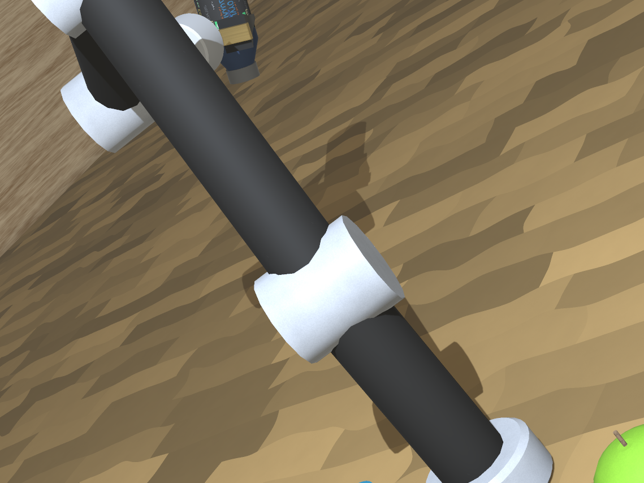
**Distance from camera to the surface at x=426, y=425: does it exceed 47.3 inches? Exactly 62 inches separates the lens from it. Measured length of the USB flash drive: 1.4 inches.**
yes

